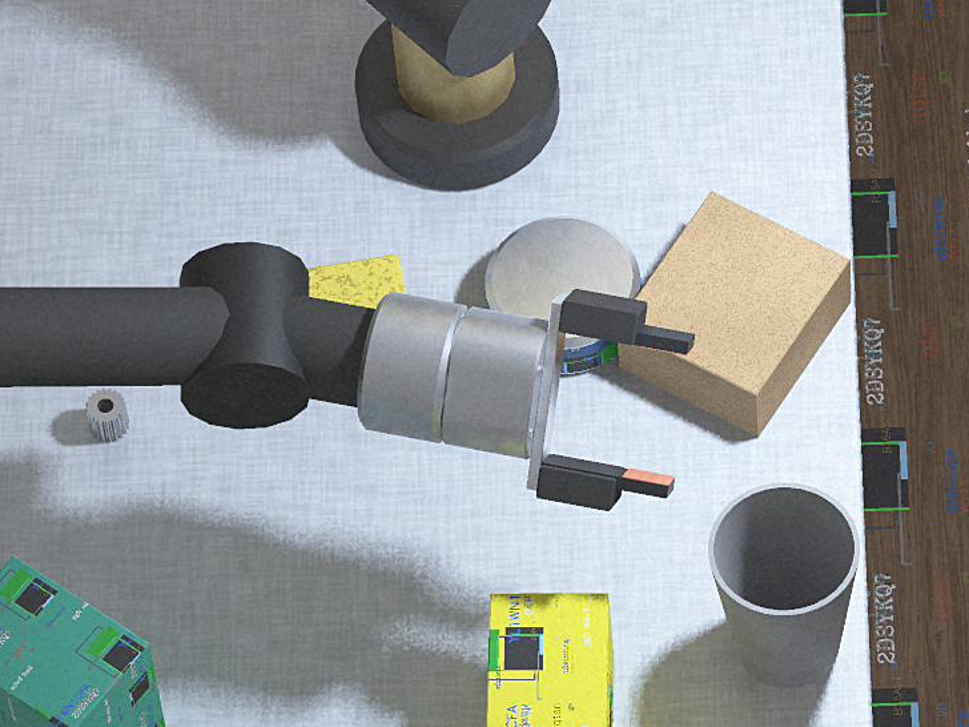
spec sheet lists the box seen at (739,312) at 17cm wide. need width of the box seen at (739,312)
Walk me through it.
True span = 17.0 cm, as given
So the width is 17.0 cm.
